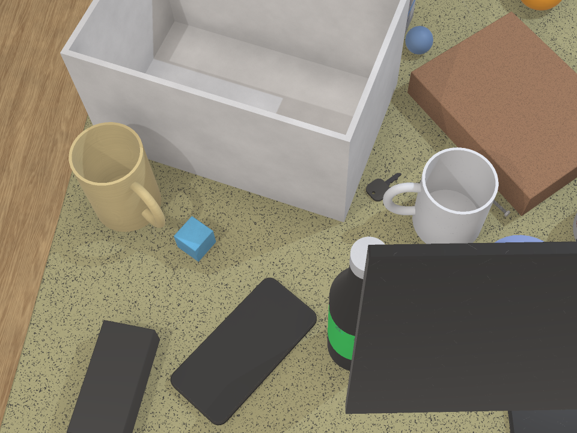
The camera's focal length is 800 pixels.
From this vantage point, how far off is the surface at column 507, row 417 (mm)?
789
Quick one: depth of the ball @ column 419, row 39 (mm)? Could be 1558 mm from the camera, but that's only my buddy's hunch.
962
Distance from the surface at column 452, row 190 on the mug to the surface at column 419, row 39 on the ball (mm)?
197
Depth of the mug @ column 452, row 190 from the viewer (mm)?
899
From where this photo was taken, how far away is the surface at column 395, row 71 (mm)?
916
